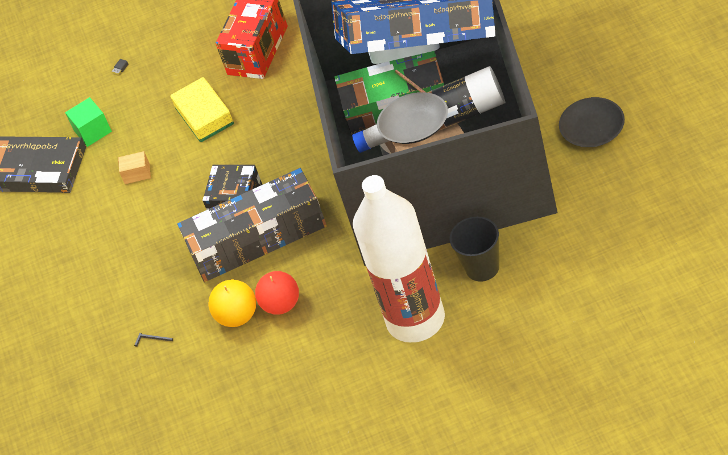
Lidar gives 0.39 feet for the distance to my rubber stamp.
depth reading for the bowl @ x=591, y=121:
10.1 feet.
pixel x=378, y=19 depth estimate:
9.5 feet.
